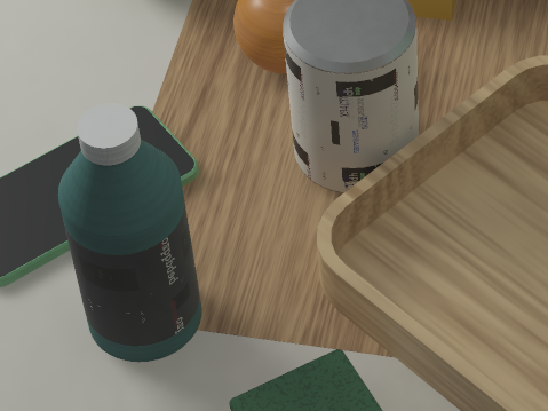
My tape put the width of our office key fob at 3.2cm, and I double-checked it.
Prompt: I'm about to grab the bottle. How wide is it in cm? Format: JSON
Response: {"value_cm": 6.2}

